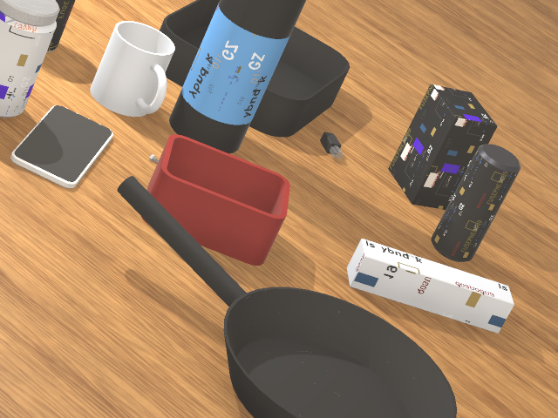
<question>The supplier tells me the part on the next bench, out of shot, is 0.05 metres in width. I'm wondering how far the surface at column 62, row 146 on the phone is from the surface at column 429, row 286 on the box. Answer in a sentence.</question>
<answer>Going straight from the surface at column 429, row 286 on the box to the surface at column 62, row 146 on the phone covers 0.42 metres.</answer>
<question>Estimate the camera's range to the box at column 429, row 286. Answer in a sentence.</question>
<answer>The box at column 429, row 286 has a depth from the camera of 2.03 metres.</answer>
